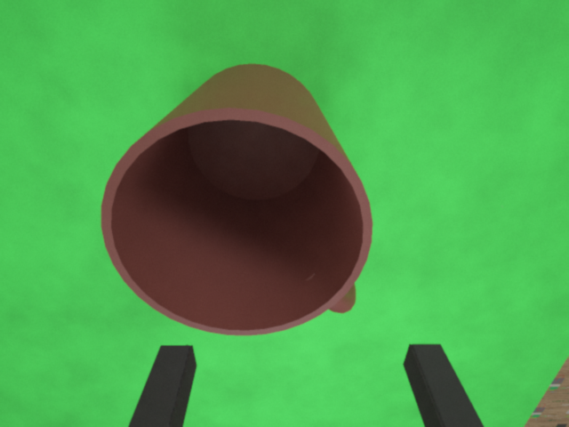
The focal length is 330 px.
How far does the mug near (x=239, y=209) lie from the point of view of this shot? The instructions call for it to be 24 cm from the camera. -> 20.4 cm.
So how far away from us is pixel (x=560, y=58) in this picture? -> 18.6 cm.
